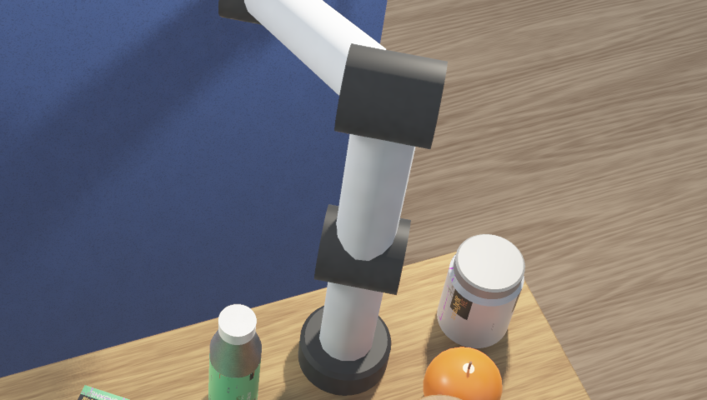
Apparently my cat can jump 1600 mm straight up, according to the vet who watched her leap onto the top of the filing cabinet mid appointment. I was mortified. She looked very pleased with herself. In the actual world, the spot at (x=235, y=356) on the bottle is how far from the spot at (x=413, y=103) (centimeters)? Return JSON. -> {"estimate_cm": 29.6}
